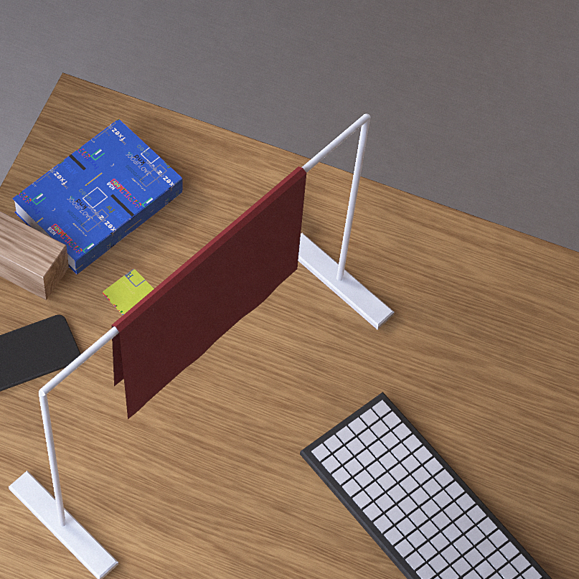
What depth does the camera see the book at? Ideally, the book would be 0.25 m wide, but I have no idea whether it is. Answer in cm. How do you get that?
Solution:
True size ≈ 18.3 cm
Endpoints: (46, 234), (154, 151)
Size in pixels = √((154 − 46)² + (234 − 151)²) = 136 px
Focal length ≈ 1790 px
Depth = focal length × true size ÷ size in pixels = 1790 × 18.3 ÷ 136 = 240.9 cm
